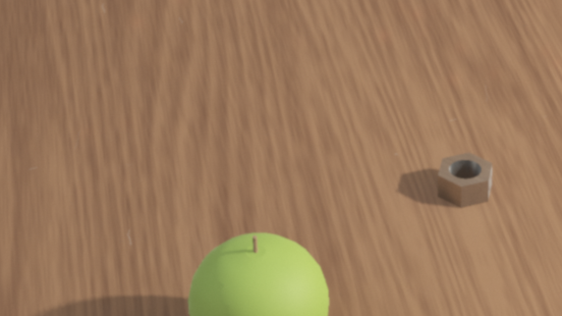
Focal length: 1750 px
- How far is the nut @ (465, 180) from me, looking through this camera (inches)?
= 42.8
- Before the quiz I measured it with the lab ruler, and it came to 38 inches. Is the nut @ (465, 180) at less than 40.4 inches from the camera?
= Yes.
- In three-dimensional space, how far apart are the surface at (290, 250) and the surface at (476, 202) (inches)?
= 6.3
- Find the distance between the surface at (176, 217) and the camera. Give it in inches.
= 38.3
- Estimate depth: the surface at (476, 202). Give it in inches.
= 38.2
